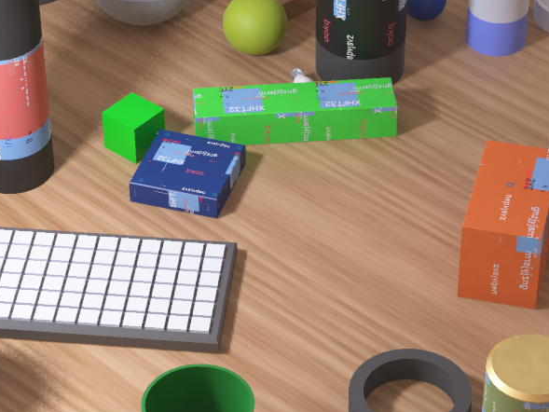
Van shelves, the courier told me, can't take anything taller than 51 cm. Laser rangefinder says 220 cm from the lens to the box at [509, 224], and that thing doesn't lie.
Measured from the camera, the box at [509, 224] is 220 cm away.
